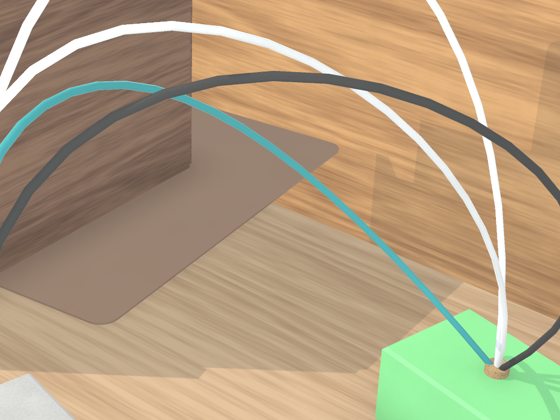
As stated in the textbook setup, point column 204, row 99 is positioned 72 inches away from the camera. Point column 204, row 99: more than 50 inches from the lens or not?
Yes
